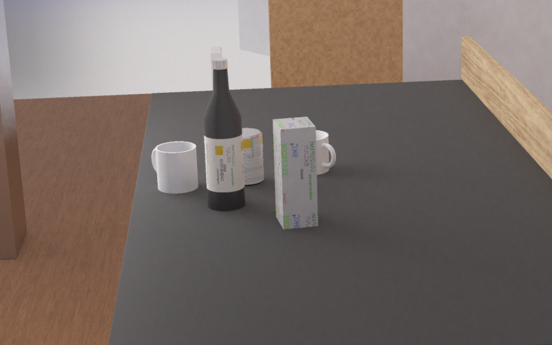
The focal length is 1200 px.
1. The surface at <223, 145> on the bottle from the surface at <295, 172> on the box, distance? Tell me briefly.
The distance is about 0.18 m.
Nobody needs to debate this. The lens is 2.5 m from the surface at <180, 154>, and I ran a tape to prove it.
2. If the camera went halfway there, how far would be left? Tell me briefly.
It works out to 1.25 m.
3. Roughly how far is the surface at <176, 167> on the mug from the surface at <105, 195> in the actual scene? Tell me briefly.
Straight line: 2.83 m.
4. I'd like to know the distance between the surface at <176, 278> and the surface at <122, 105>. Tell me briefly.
4.81 m
